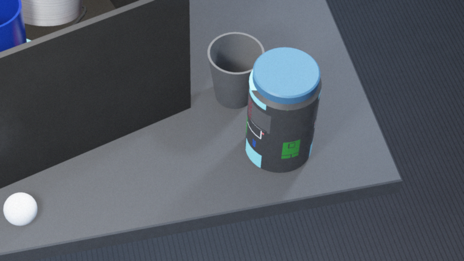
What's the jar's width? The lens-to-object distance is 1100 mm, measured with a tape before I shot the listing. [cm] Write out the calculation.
Depth: about 110.0 cm (your figure)
Edges: (247, 107), (317, 112)
Size in pixels = sqrt((317 - 247)^2 + (112 - 107)^2) = 70 px
Focal length: about 890 px
Real size = depth * size in pixels / focal length = 110.0 * 70 / 890 = 8.7 cm
